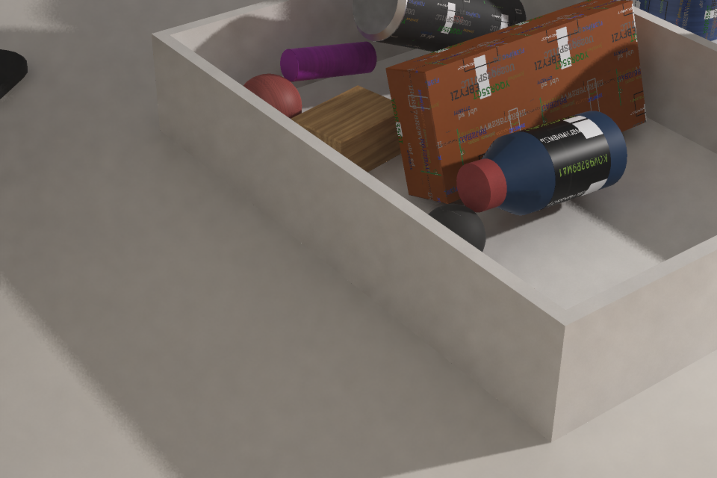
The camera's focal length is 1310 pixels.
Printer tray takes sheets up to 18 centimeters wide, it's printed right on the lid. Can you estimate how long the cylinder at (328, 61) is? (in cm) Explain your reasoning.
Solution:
Depth ≈ 92.0 cm
Opposite edges: (280, 66), (376, 56)
Span in the image = √((376 - 280)² + (66 - 56)²) = 97 px
Real span = depth · span in the image / focal length = 92.0 · 97 / 1310 = 6.8 cm
